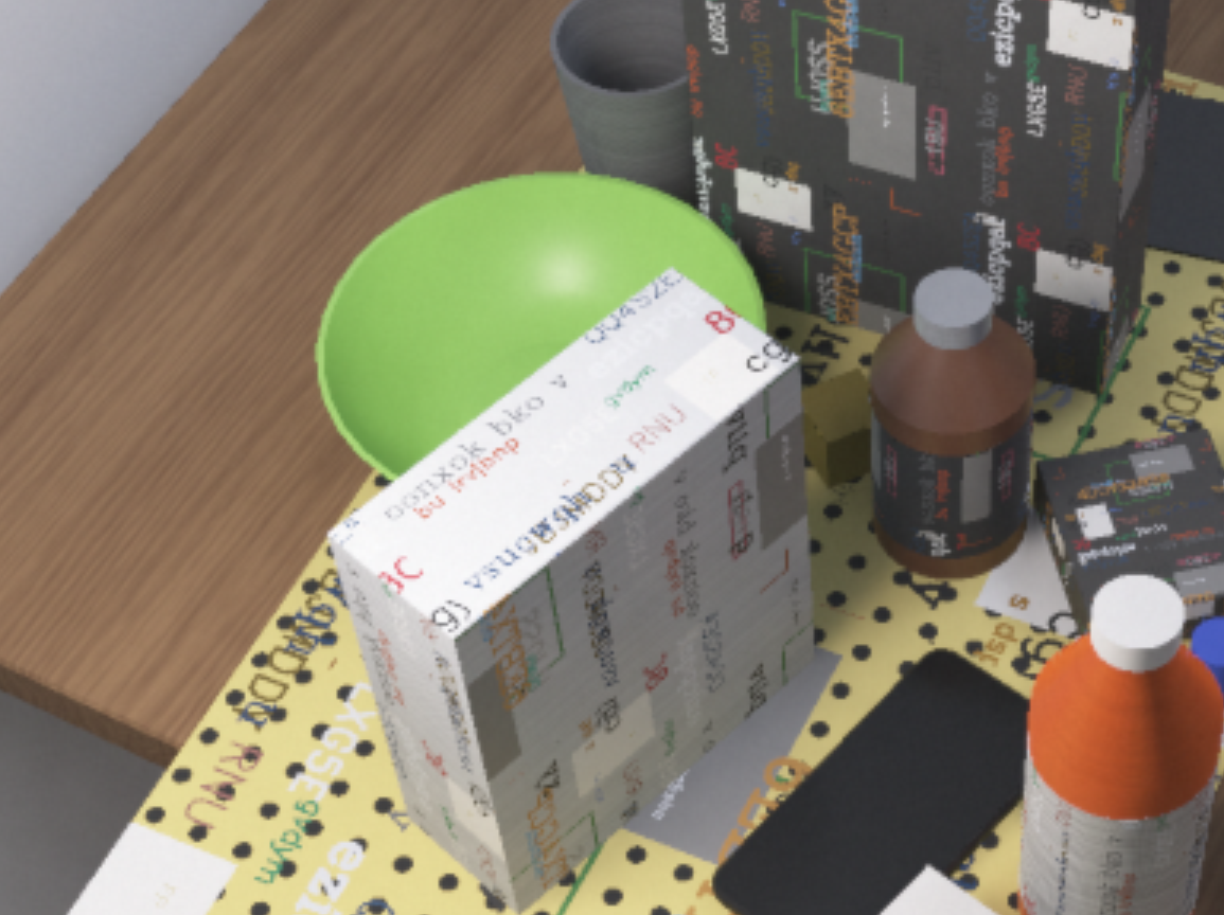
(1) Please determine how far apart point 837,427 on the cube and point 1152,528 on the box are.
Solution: That's roughly 5.4 inches.
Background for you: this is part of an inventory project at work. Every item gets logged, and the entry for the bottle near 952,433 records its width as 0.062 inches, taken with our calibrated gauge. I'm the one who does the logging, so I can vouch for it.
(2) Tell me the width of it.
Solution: Roughly 2.4 inches. The 0.062 inches figure must have the wrong number or unit.
